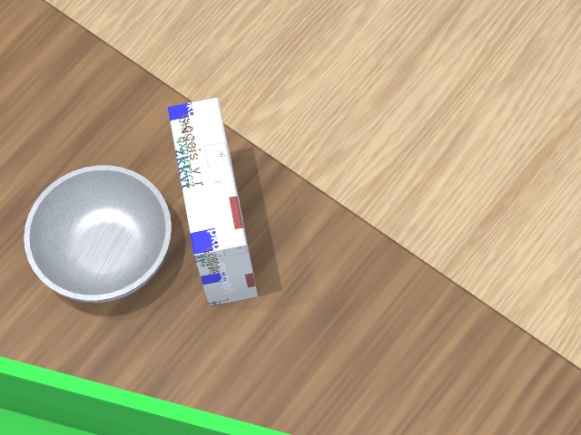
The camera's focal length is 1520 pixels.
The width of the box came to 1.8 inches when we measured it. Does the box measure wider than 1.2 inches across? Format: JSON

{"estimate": true}

